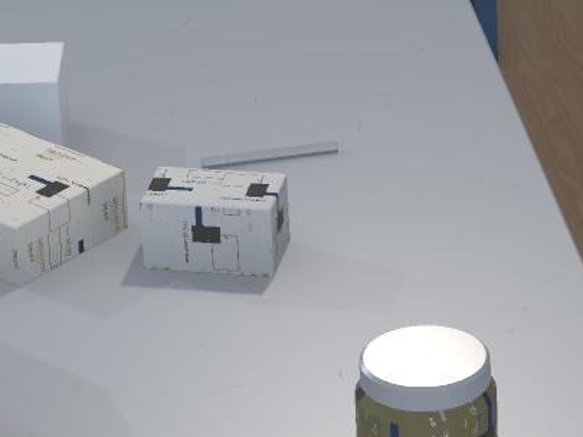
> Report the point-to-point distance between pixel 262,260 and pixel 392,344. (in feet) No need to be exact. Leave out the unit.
1
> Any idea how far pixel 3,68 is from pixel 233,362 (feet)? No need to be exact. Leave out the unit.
1
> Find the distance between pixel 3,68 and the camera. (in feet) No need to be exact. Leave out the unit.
8
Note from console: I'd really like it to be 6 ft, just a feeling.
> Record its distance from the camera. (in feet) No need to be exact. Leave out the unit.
8
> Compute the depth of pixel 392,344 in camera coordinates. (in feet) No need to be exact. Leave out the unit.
7
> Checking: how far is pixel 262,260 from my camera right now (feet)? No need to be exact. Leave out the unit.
8
